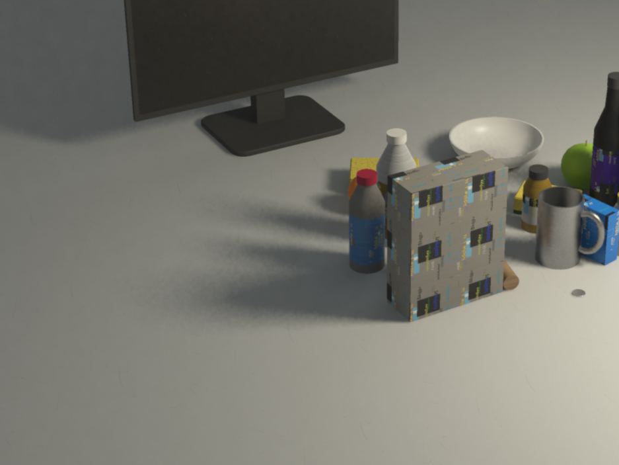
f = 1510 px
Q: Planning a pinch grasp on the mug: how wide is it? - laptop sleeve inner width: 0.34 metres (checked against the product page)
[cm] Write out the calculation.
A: Distance from the camera ≈ 223.5 cm
Edges: (536, 226), (603, 230)
Size in the image = √((603 − 536)² + (230 − 226)²) = 67 px
Physical size = distance from the camera × size in the image ÷ focal length = 223.5 × 67 ÷ 1510 = 9.9 cm
